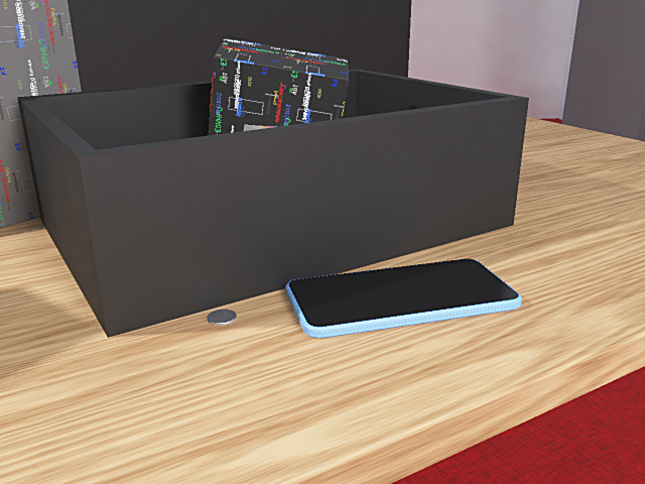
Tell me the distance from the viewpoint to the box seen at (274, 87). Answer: 545 millimeters
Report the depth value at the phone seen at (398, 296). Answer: 429 millimeters
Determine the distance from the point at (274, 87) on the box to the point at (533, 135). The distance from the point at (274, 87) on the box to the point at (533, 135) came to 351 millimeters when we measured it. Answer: 351 millimeters
